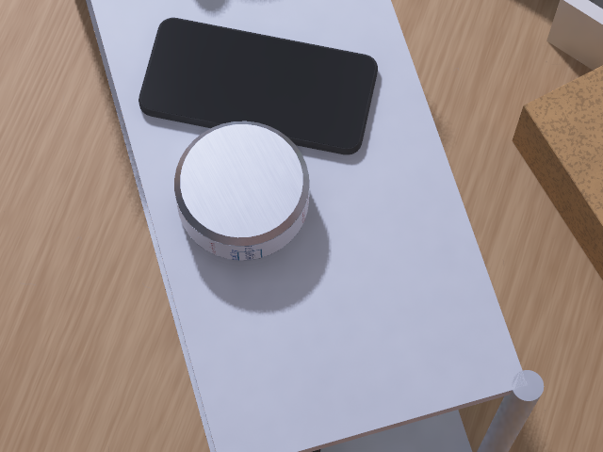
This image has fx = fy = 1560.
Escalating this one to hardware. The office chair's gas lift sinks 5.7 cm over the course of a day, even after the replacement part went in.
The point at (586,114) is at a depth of 125.3 cm.
